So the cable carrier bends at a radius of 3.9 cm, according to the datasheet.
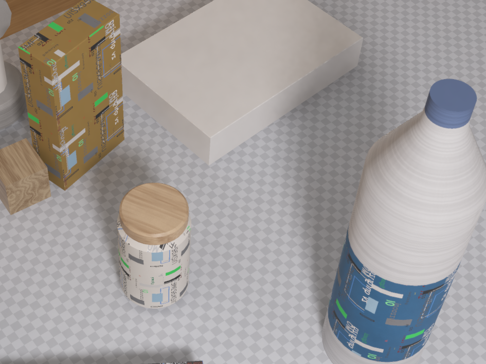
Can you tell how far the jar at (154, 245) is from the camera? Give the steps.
Actual size: about 6.1 cm
Endpoints: (118, 245), (190, 245)
Apparent size = 190 - 118 = 72 px
Focal length: about 970 px
Distance from the camera = focal length * actual size / apparent size = 970 * 6.1 / 72 = 82.2 cm
